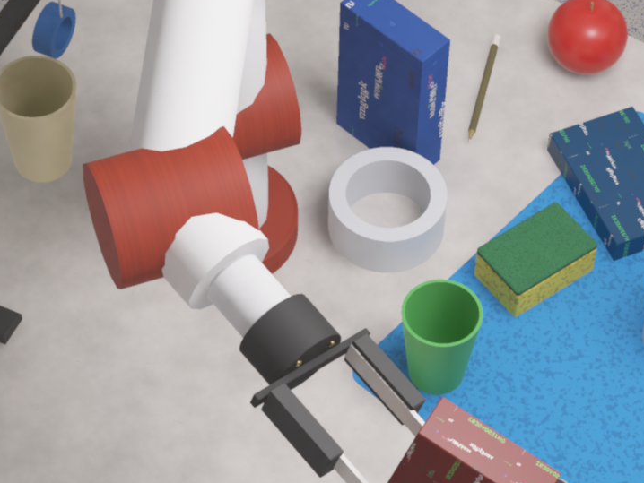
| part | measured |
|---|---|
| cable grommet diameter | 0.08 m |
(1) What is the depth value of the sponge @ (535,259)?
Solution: 2.14 m.
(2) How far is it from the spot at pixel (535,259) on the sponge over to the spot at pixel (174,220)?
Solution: 0.47 m.
